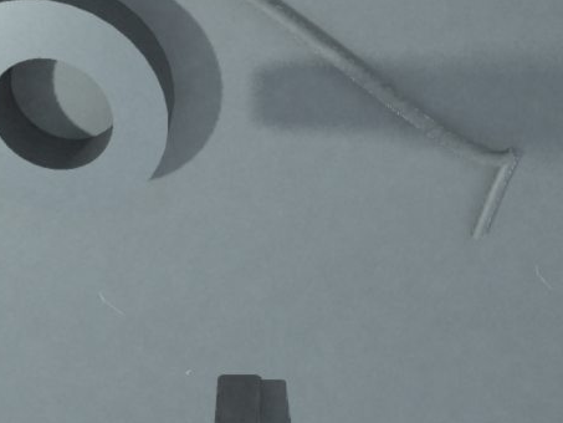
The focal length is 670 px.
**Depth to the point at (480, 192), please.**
About 217 mm.

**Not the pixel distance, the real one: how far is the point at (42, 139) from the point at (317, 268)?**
About 98 mm.

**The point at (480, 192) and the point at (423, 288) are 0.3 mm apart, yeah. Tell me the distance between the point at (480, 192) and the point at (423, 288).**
Roughly 41 mm. The 0.3 mm figure must have the wrong number or unit.

